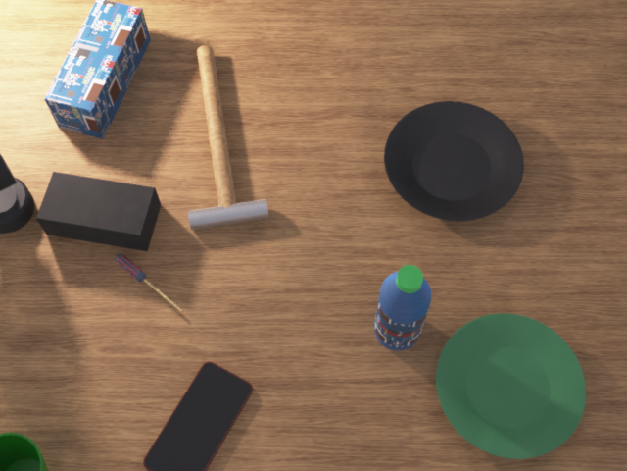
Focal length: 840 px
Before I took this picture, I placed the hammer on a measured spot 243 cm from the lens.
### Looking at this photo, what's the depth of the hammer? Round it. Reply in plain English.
The range from the camera to the hammer is 243 cm.

